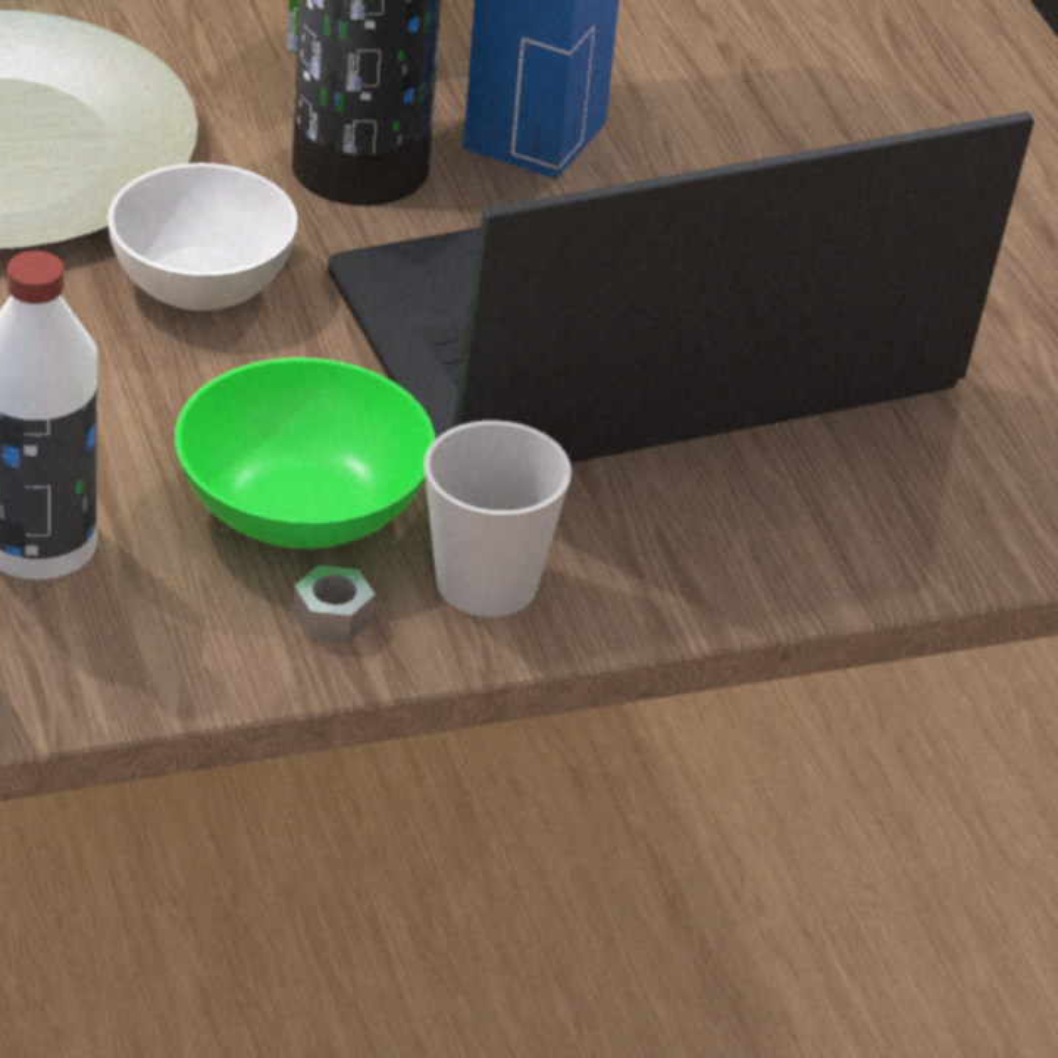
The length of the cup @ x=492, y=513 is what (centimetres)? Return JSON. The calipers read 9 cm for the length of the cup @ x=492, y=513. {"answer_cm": 9}
